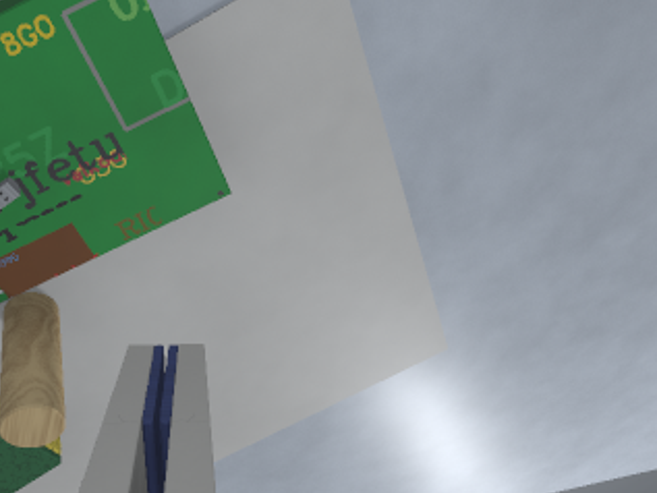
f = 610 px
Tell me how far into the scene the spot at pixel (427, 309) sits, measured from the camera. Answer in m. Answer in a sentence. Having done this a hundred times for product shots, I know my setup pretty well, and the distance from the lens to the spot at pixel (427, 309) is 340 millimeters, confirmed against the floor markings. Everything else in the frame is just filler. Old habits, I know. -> The distance between the lens and the spot at pixel (427, 309) is 0.34 m.
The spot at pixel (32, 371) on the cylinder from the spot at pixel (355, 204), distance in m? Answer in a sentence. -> As the crow flies, the spot at pixel (32, 371) on the cylinder to the spot at pixel (355, 204) is 0.153 m.
